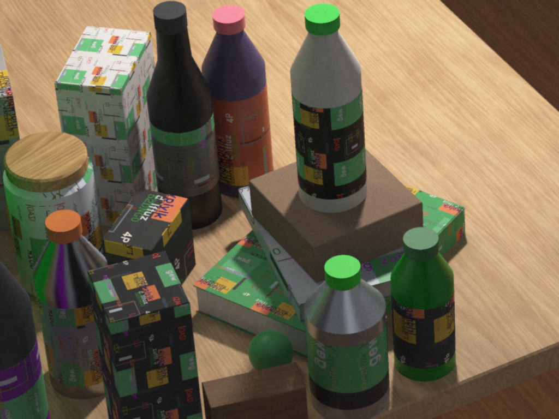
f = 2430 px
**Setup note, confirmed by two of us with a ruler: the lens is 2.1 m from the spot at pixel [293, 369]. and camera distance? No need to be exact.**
From what you told me, 2.1 m.

